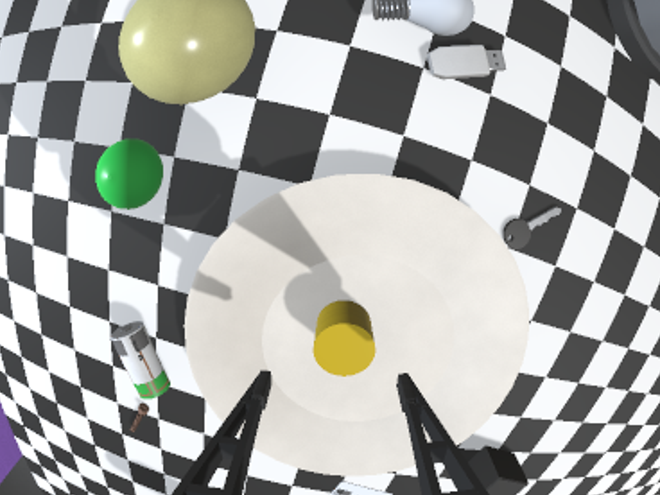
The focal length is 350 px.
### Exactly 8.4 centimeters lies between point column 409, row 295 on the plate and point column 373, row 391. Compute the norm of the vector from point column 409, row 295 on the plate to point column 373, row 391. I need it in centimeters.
8.4 centimeters

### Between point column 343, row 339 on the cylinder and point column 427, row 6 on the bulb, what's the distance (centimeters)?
around 20 centimeters

